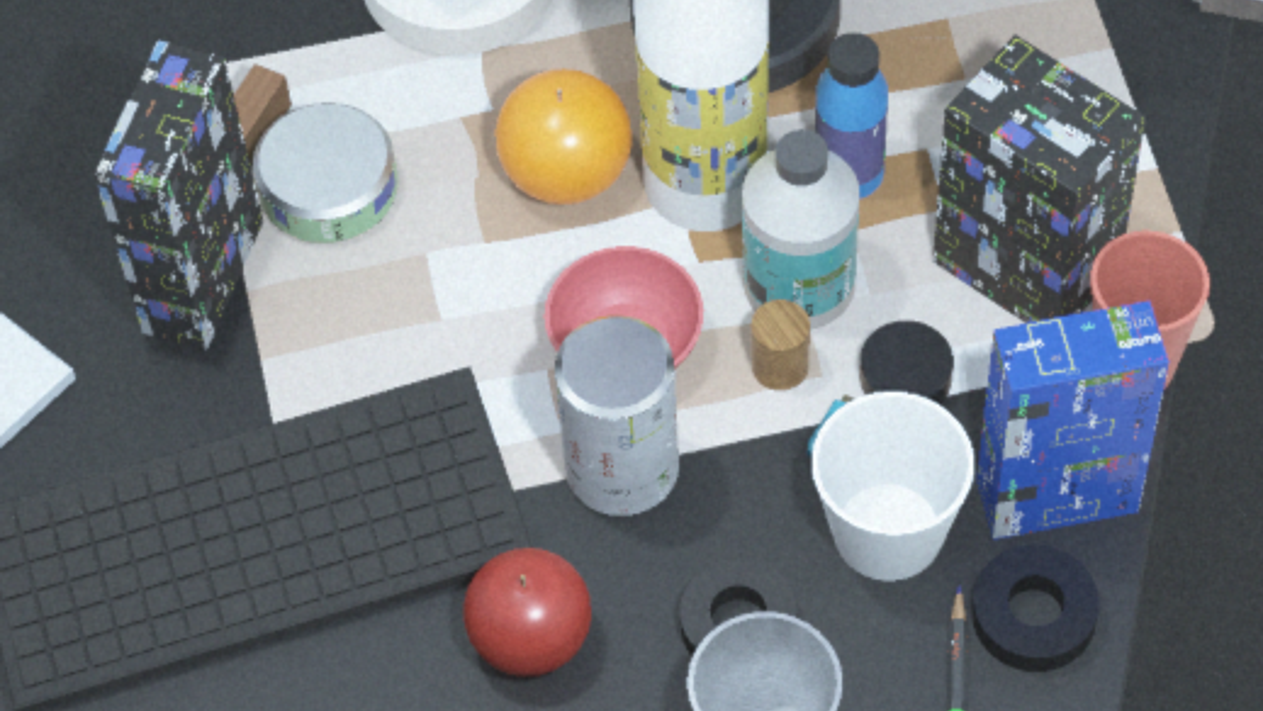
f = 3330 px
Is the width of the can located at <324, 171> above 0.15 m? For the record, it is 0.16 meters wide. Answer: yes
